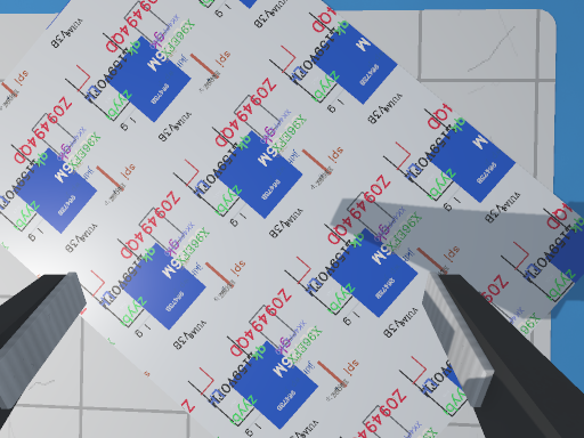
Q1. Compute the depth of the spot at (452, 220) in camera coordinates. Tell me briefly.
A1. Depth: 188 millimeters.

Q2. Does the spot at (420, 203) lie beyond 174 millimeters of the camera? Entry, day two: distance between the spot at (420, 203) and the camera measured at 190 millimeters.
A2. Yes

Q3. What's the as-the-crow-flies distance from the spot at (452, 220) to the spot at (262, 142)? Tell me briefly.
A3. I get 107 millimeters.

